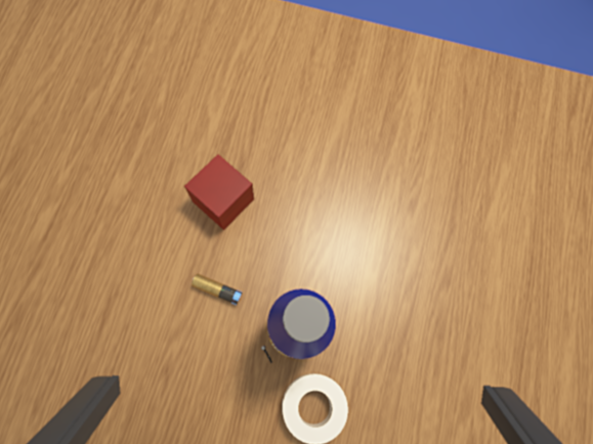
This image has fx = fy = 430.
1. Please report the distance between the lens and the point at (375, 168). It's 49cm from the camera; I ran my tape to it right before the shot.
49cm
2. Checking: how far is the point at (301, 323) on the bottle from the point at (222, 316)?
roughly 17.2cm
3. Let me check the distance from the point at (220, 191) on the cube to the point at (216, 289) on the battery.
roughly 9.7cm
